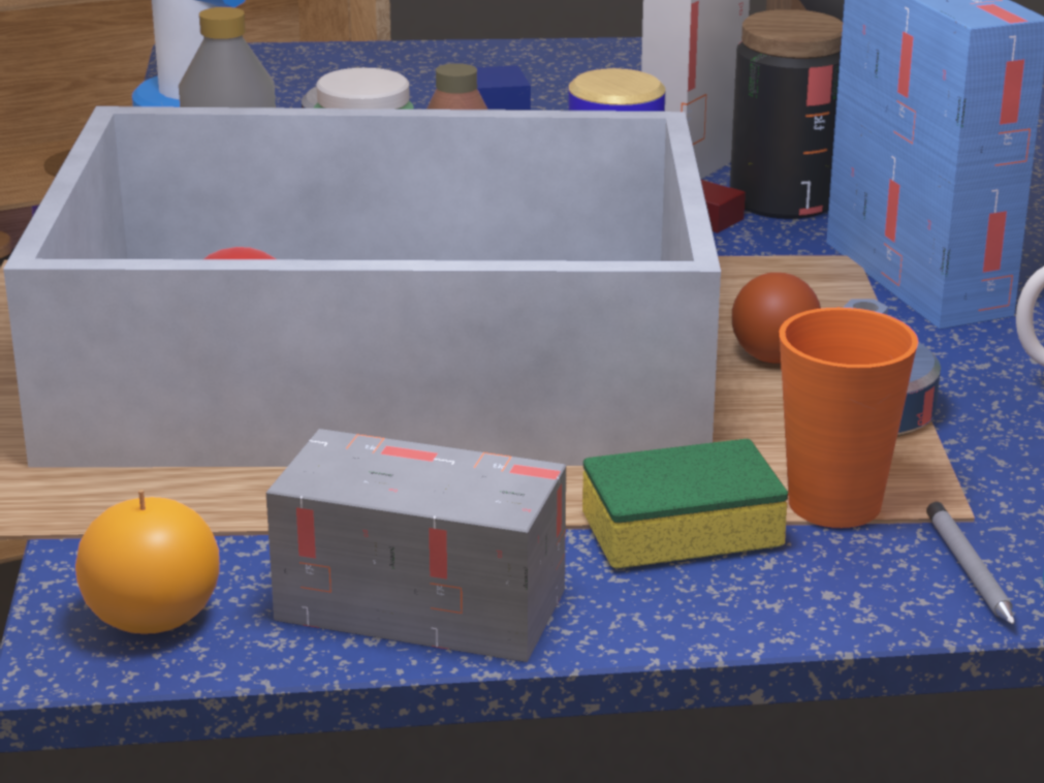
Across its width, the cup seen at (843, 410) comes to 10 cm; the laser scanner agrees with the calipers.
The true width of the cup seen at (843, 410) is 10 cm.
